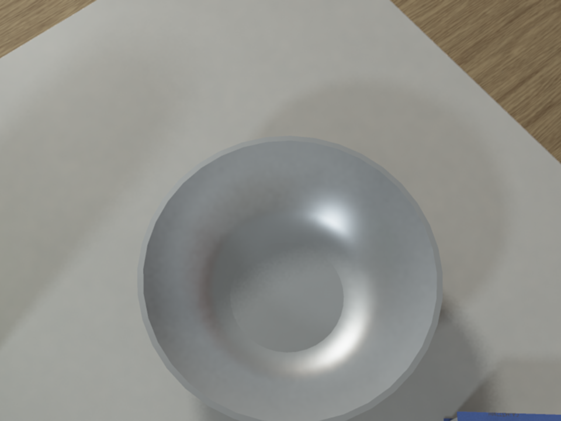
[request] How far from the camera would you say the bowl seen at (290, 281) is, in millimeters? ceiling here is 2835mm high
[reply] 418
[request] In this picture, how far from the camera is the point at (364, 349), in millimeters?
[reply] 395
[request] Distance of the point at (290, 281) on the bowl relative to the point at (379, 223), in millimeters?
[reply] 60
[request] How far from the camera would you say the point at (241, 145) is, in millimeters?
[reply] 399
